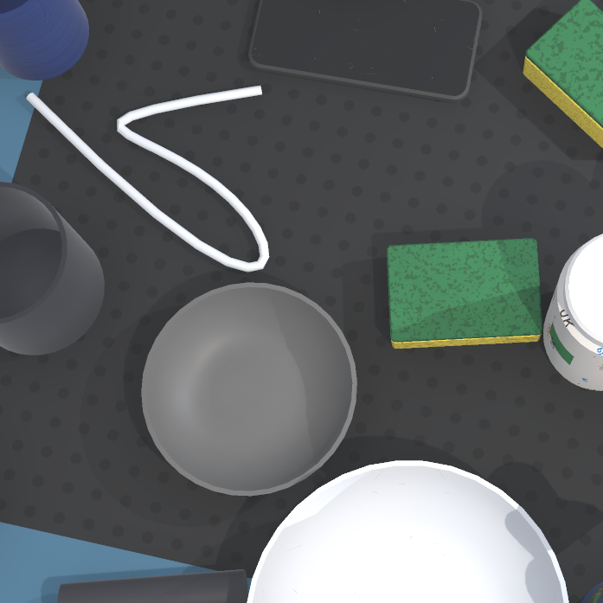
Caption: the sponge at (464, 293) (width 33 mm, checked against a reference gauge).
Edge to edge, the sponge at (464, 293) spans 33 mm.
